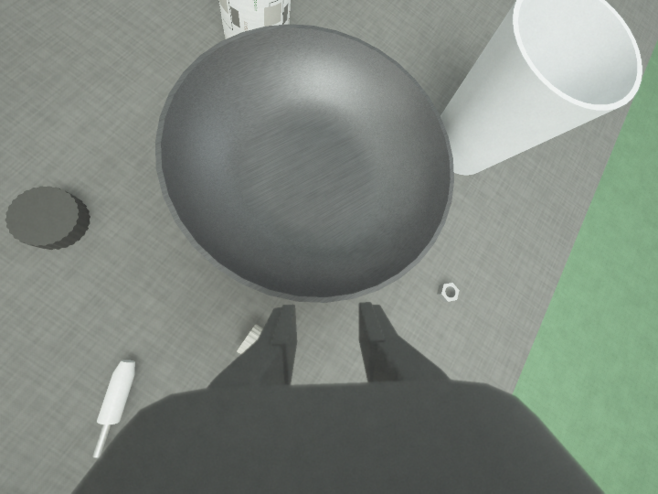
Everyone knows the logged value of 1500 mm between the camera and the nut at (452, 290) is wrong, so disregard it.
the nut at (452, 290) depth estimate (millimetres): 222
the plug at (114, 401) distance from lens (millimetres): 163
